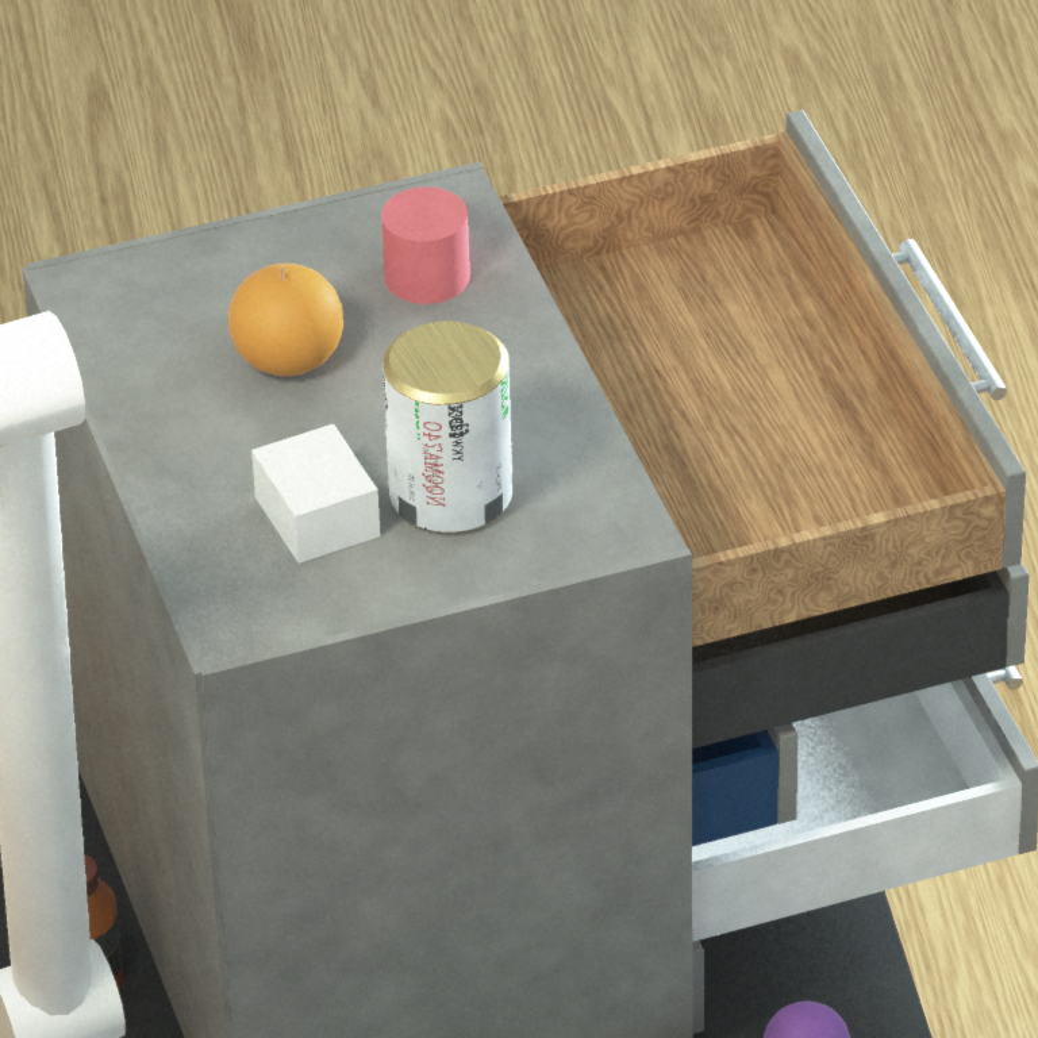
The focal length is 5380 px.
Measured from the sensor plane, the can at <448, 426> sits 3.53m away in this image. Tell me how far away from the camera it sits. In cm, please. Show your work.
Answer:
Depth ~ 353.0 cm (as stated)
So the depth is 353.0 cm.
